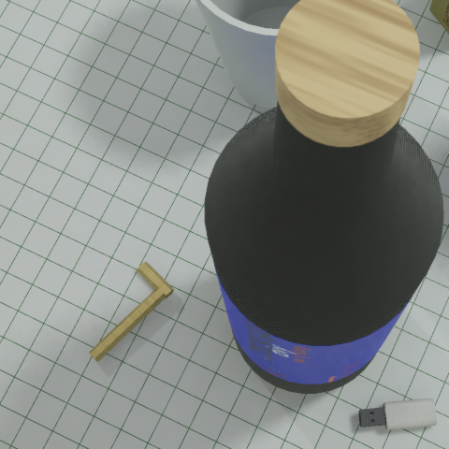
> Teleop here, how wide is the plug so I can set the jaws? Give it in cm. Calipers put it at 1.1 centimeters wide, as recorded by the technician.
1.1 cm.
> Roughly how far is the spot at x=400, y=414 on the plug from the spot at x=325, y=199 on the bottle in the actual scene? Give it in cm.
21.3 cm.
